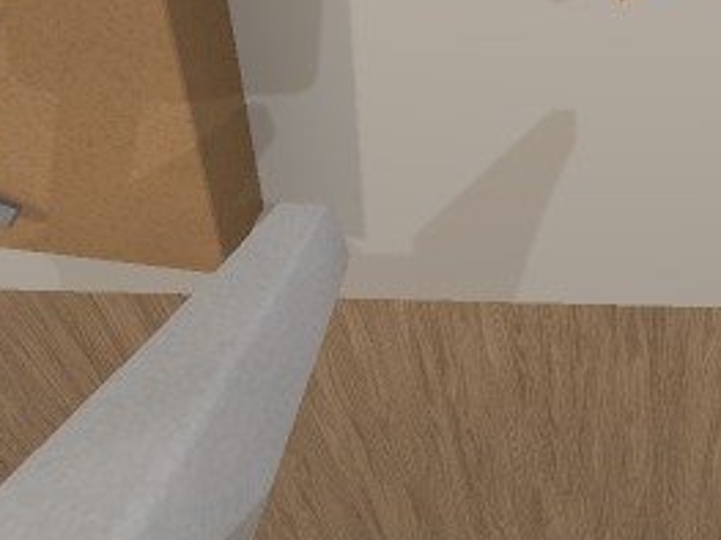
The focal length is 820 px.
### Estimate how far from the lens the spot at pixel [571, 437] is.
1718 mm.

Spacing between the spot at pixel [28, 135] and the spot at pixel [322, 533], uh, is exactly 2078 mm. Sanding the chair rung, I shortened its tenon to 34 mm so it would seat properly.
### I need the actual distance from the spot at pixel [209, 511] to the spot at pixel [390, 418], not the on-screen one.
1741 mm.

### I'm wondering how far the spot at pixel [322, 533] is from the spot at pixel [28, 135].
2078 mm.

